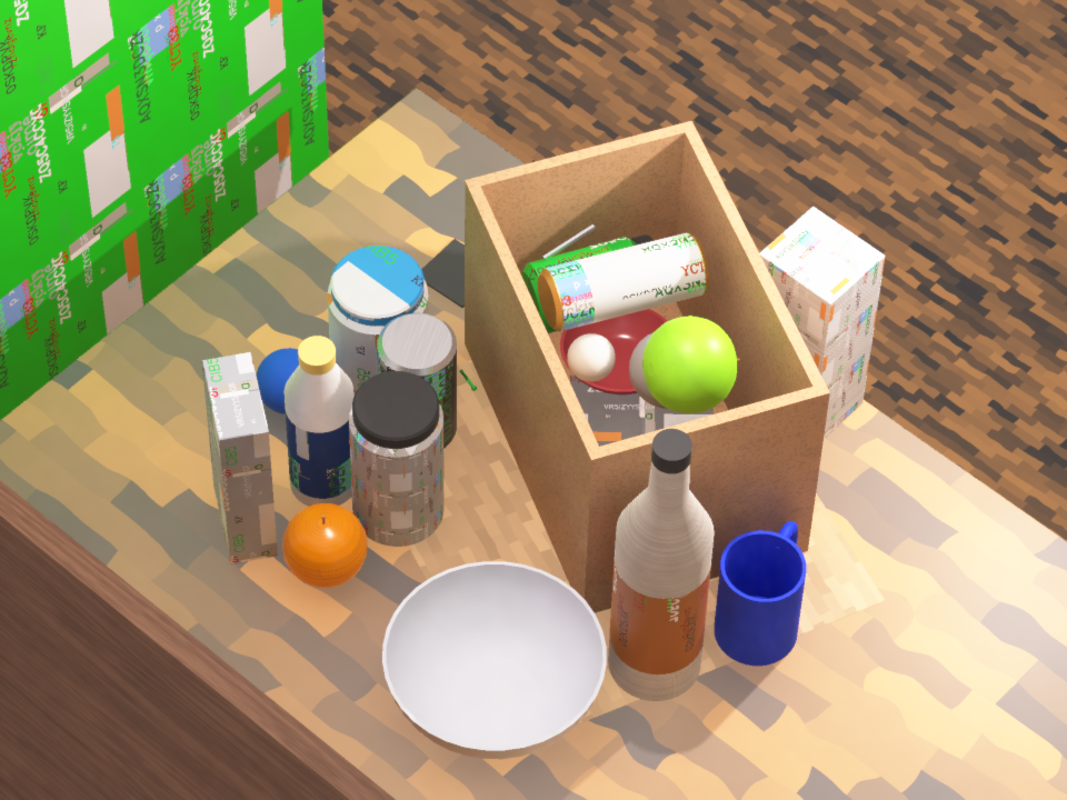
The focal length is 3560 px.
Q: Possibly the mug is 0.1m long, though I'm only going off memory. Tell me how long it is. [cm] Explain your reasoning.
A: Distance from the camera ~ 288.9 cm
Endpoints: (753, 664), (767, 531)
Size in the image = sqrt((767 - 753)**2 + (664 - 531)**2) = 134 px
Actual size = distance from the camera * size in the image / focal length = 288.9 * 134 / 3560 = 10.9 cm
